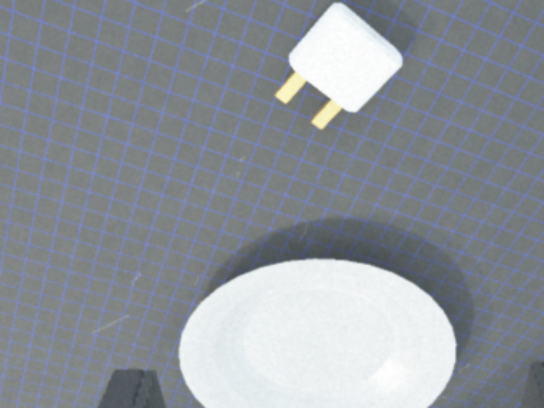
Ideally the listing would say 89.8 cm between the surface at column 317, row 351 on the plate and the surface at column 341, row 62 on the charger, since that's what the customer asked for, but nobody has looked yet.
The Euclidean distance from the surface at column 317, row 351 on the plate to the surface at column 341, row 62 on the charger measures 20.7 cm.
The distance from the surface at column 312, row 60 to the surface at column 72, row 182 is 15 cm.
